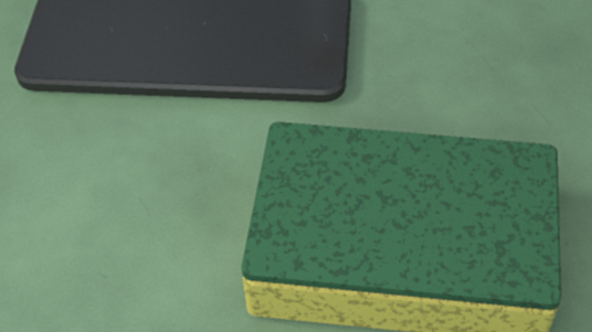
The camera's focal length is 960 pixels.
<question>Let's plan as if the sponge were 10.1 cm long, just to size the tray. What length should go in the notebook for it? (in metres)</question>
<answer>0.114 m.</answer>
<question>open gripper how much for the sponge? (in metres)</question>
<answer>0.079 m.</answer>
